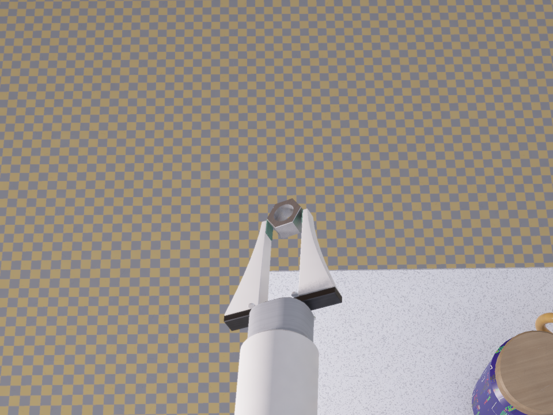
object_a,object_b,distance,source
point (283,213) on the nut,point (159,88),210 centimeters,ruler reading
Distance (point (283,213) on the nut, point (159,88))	210 centimeters
